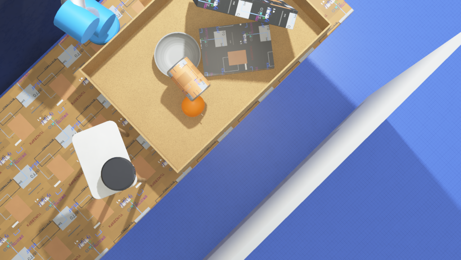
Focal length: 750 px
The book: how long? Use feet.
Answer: About 0.7ft.
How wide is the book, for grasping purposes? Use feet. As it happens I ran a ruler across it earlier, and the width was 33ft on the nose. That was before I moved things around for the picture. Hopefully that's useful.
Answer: I think there's been a mix-up: it looks like 0.5ft, not 33ft.
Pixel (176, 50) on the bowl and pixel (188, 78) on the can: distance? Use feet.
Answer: It comes to 0.6ft.
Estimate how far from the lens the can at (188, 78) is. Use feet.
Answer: Somewhere near 6.8ft.
